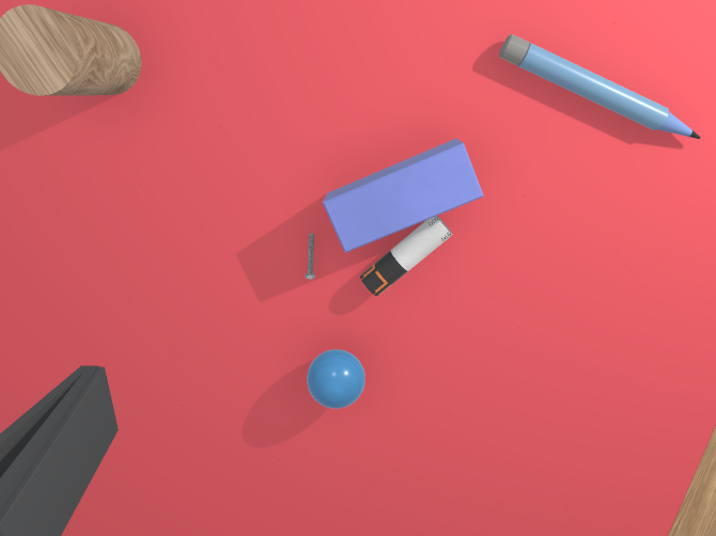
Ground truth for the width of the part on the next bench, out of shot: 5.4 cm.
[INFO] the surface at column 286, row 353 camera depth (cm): 43.4
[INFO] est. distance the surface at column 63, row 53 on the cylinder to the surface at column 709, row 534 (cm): 162.5
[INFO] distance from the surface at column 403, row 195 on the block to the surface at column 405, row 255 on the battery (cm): 4.7
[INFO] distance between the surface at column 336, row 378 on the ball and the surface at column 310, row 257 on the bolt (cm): 8.2
